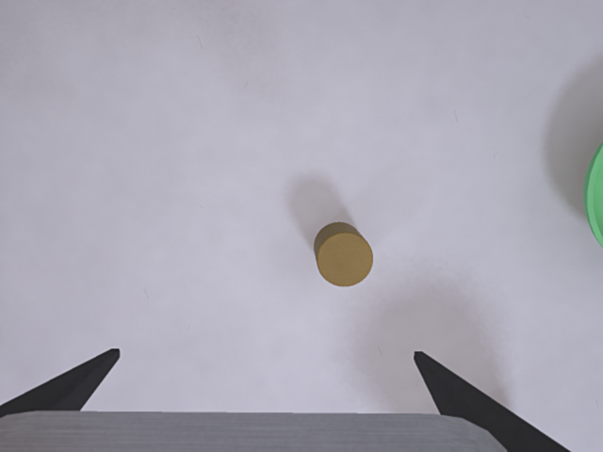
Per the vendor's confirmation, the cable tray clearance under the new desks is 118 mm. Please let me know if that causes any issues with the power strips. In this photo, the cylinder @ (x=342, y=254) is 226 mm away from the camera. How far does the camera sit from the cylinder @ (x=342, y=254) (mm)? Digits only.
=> 226
